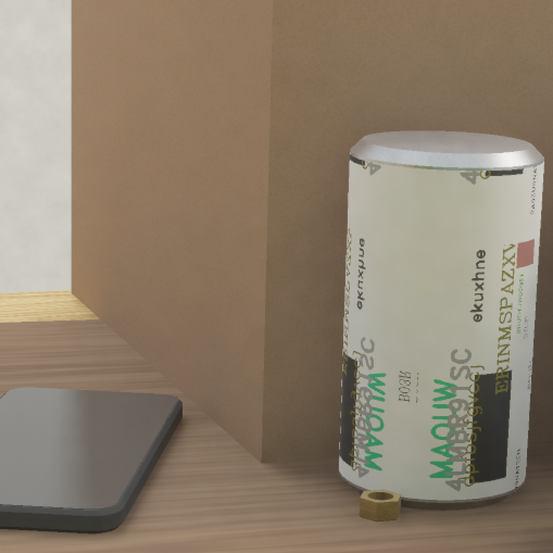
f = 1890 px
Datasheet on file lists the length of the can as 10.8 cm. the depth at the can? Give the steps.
True span ≈ 10.8 cm (your figure)
Edge pixels: (428, 508), (448, 132)
Span in the image = √((448 − 428)² + (508 − 132)²) = 377 px
Depth = focal length × true span / span in the image = 1890 × 10.8 / 377 = 54.1 cm
